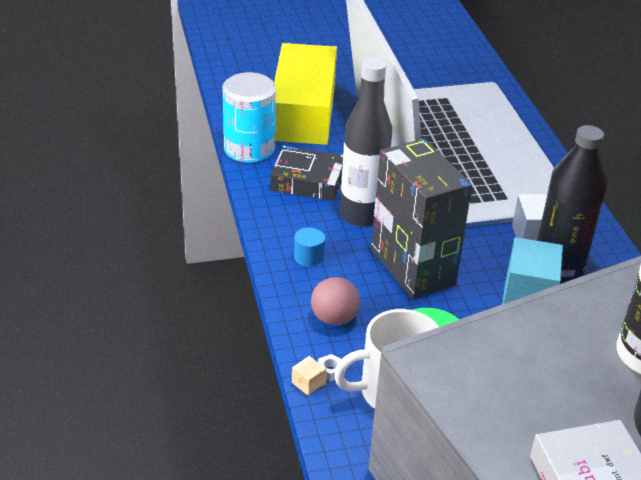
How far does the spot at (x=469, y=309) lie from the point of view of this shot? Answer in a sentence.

I'd say 1281 millimeters.

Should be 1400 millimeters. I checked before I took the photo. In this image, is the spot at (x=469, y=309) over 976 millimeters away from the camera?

Yes.

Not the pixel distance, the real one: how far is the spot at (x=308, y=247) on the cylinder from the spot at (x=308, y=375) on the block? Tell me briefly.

Straight line: 232 millimeters.

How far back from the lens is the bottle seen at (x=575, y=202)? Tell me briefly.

1354 millimeters.

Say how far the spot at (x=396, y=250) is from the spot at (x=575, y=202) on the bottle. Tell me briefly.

Straight line: 242 millimeters.

